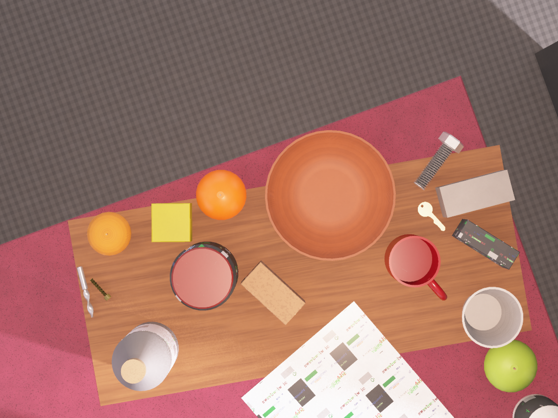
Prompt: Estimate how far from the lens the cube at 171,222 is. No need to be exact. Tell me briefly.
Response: 2.3 m, roughly.

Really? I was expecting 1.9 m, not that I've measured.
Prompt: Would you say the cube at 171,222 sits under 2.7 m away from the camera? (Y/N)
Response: Y

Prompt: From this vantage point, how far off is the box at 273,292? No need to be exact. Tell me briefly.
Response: I'd say 2.3 m.

